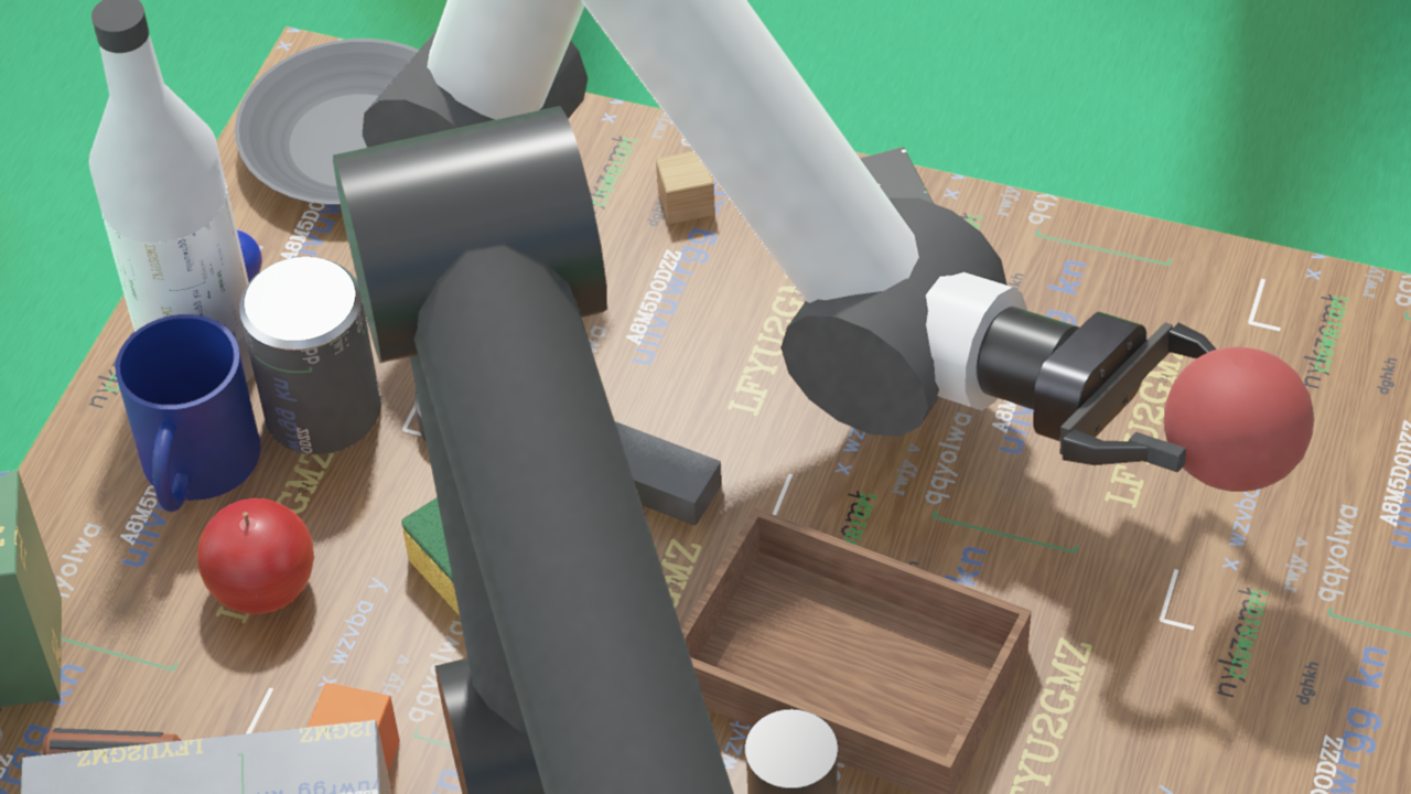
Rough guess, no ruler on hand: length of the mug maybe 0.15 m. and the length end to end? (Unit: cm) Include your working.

Depth ≈ 186.3 cm
Edge pixels: (164, 318), (216, 497)
Size in pixels = √((216 − 164)² + (497 − 318)²) = 186 px
Focal length ≈ 3030 px
True size = depth × size in pixels ÷ focal length = 186.3 × 186 ÷ 3030 = 11.4 cm
